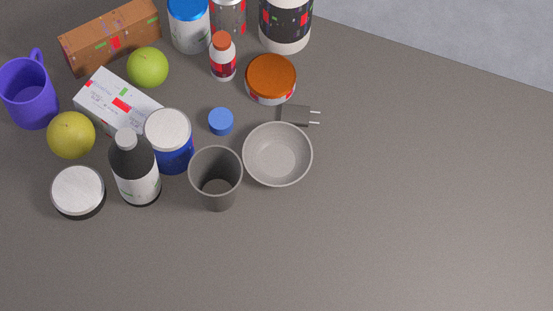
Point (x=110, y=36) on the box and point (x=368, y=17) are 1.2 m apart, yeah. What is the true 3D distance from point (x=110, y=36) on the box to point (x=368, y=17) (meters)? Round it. 1.2
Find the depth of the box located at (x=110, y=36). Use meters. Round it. 1.6
